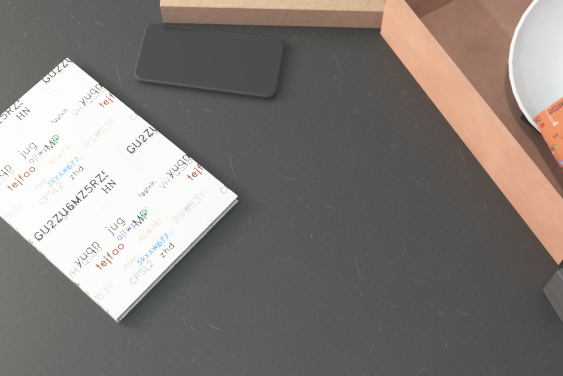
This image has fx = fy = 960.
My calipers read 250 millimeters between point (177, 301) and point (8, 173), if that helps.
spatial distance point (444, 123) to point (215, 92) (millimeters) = 279
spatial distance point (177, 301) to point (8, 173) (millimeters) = 250
